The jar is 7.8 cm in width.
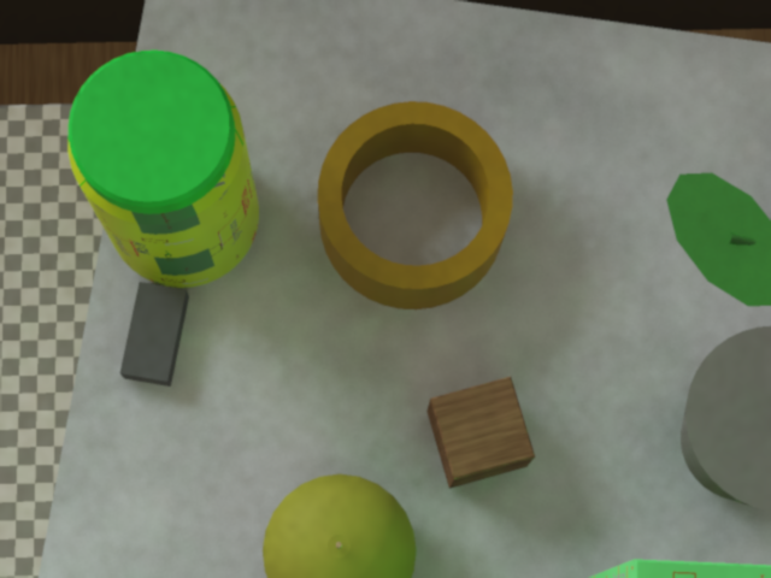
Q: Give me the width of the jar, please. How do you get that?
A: Physical size = 7.8 cm, as given
Answer: 7.8 cm
